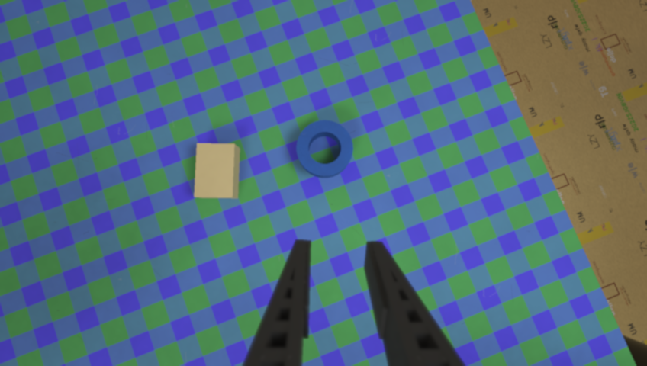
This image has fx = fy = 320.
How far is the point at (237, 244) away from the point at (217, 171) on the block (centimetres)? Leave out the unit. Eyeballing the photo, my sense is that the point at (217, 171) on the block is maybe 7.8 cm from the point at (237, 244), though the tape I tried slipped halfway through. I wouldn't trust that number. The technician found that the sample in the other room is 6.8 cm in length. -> 7.6
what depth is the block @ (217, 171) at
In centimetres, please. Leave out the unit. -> 30.4
